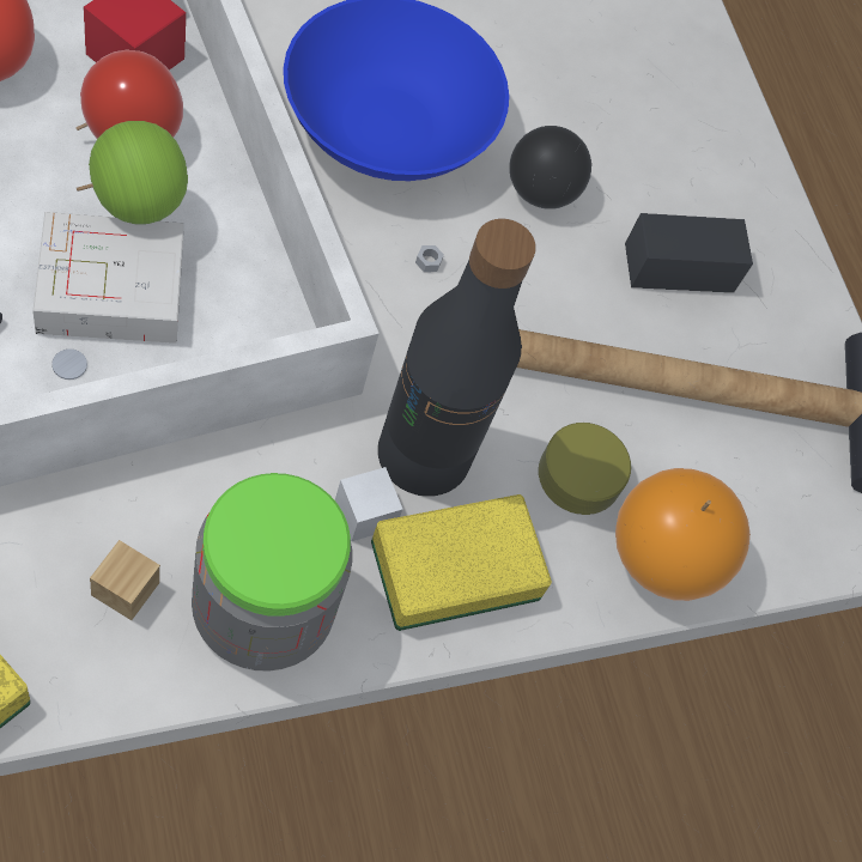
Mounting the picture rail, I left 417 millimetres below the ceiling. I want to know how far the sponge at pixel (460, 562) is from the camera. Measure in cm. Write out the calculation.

Actual size: about 6.5 cm
Opposite edges: (449, 508), (472, 614)
Apparent size = sqrt((472 - 449)^2 + (614 - 508)^2) = 108 px
Focal length: about 1430 px
Depth = focal length * actual size / apparent size = 1430 * 6.5 / 108 = 86.1 cm
